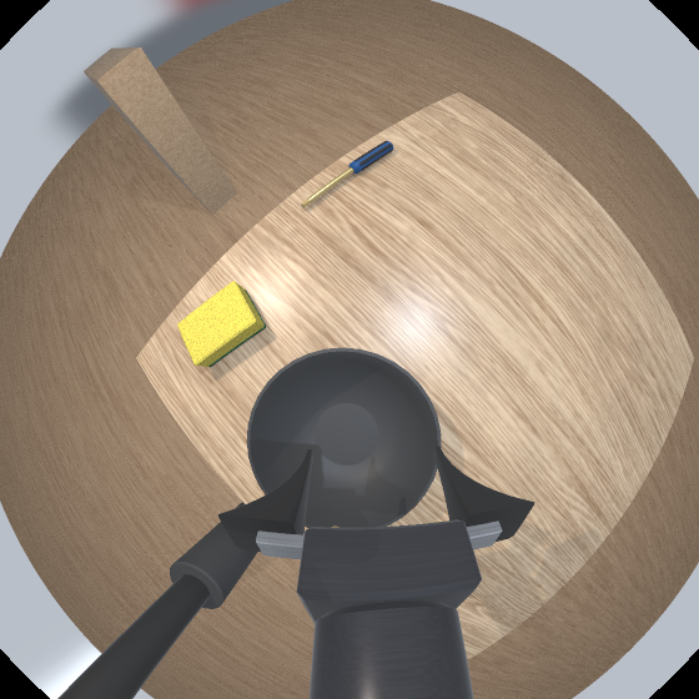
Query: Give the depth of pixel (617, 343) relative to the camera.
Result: 284 millimeters
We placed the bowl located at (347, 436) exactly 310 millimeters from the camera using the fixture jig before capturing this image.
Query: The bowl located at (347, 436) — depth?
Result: 310 millimeters
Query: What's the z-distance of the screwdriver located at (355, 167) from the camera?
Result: 337 millimeters
